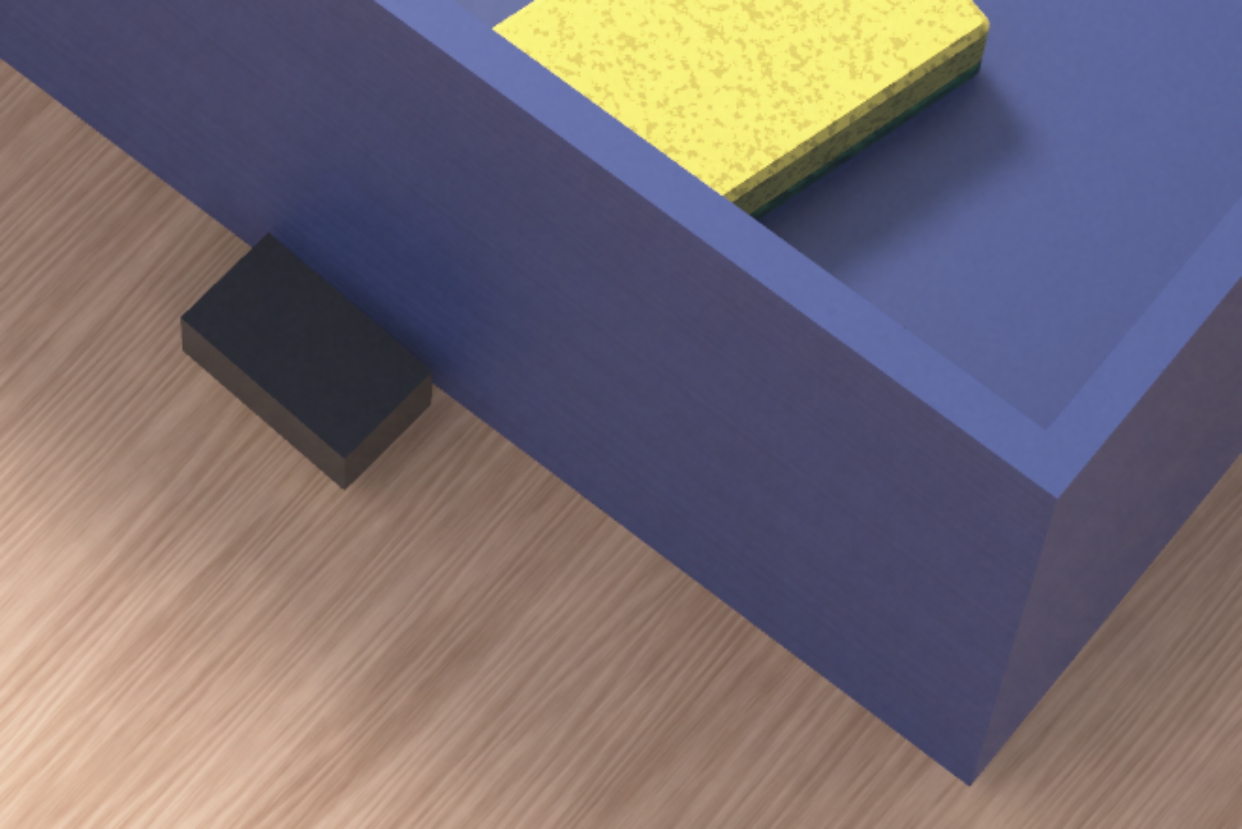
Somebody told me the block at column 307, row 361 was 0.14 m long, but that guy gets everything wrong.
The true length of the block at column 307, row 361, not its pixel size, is 0.05 m.
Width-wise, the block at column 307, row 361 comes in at 0.03 m.
